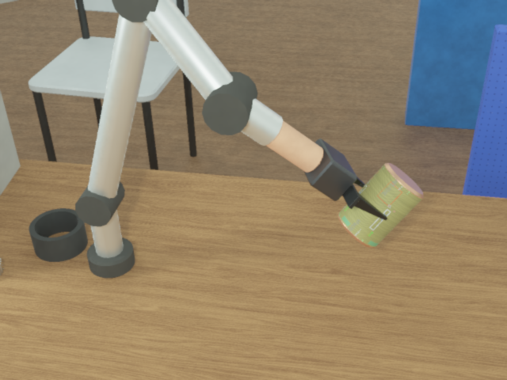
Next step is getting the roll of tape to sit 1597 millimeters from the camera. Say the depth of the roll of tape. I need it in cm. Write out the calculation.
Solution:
True span: about 9.2 cm
Endpoints: (31, 241), (84, 228)
Span in the image = sqrt((84 - 31)^2 + (241 - 228)^2) = 55 px
Focal length: about 660 px
Depth = focal length * true span / span in the image = 660 * 9.2 / 55 = 110.4 cm
